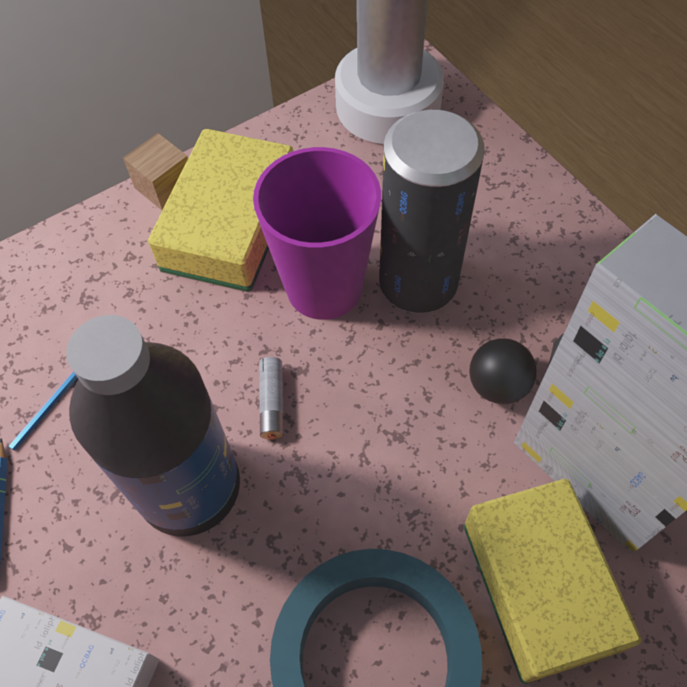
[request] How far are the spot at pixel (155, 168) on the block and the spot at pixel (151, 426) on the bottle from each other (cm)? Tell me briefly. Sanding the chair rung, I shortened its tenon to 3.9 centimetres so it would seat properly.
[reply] Estimated: 26 centimetres.
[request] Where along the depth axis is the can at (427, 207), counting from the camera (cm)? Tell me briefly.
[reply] 40.8 centimetres, roughly.
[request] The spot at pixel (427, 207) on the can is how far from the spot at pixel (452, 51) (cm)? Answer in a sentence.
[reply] It comes to 155.5 centimetres.
